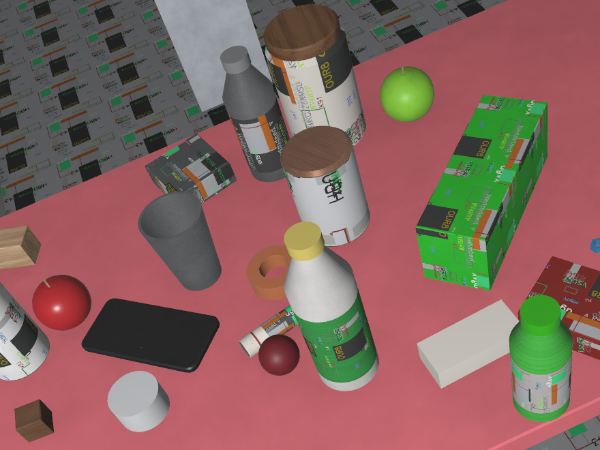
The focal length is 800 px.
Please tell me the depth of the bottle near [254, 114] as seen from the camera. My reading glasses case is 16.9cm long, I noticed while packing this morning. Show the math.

Physical size ≈ 16.0 cm
Opposite edges: (232, 47), (276, 180)
Apparent size = sqrt((276 - 232)^2 + (180 - 47)^2) = 140 px
Distance from the camera = focal length * physical size / apparent size = 800 * 16.0 / 140 = 91.4 cm
